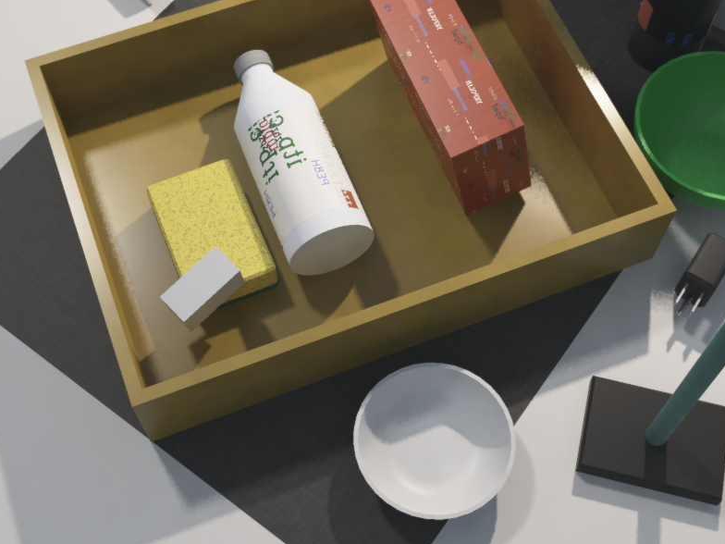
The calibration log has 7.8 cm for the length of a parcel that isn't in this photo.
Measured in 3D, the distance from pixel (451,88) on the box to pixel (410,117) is 11.3 cm.
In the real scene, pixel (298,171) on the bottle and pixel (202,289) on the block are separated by 11.3 cm, point to point.
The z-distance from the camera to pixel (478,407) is 79.4 cm.
